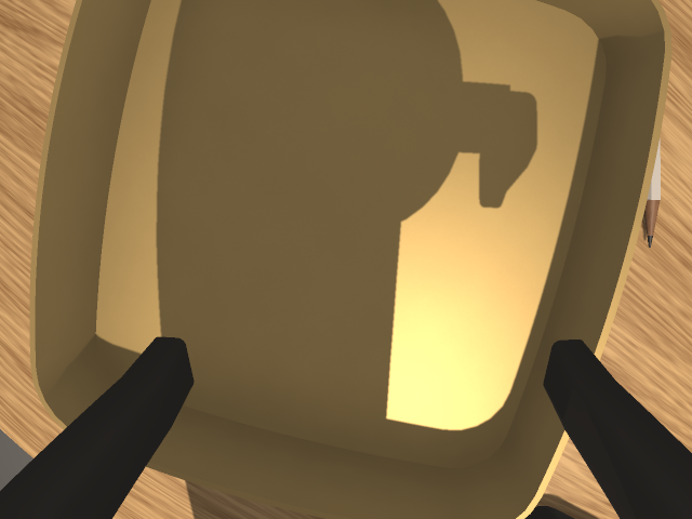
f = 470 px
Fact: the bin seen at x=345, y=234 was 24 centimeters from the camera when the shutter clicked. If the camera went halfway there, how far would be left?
12 centimeters
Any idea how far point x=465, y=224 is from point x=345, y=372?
About 10.2 centimeters
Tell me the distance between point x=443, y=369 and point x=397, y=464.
About 6.4 centimeters
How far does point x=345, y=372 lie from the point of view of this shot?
About 25.3 centimeters
